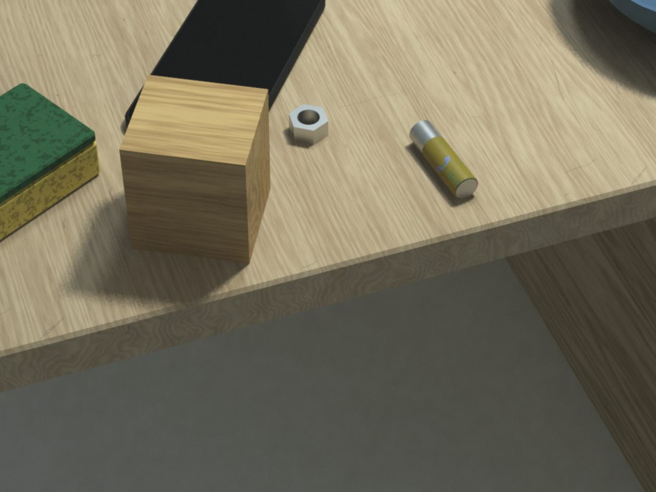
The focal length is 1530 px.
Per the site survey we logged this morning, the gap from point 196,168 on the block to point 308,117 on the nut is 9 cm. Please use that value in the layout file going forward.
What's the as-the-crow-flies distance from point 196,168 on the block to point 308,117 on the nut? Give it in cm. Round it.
Point 196,168 on the block and point 308,117 on the nut are 9 cm apart.
